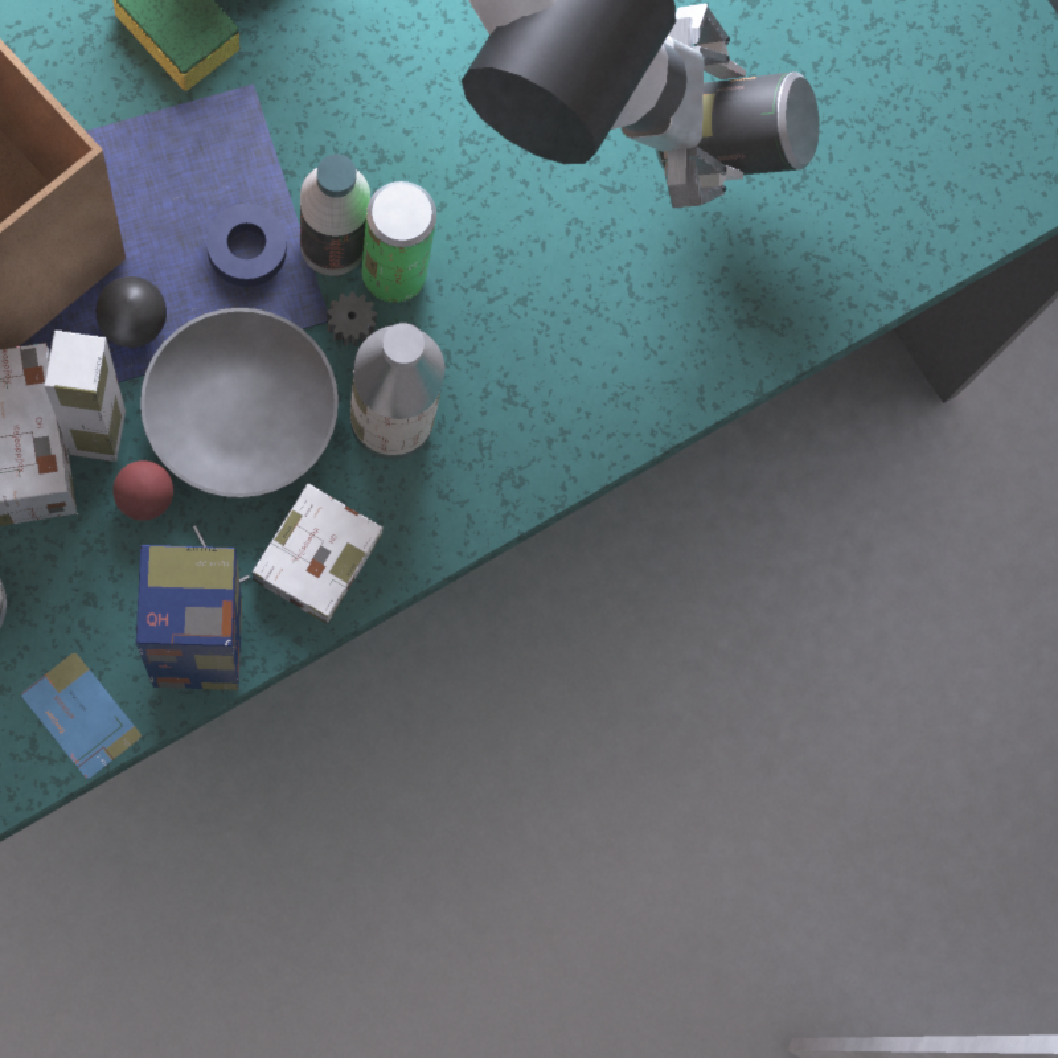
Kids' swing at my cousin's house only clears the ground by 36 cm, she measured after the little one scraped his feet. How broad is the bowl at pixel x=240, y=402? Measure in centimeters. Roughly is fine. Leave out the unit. 15
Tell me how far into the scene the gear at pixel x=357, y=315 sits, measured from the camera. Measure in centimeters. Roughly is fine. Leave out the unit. 173
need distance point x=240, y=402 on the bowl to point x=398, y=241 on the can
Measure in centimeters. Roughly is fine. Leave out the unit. 20
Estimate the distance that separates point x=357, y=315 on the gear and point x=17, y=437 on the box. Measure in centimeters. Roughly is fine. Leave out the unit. 29
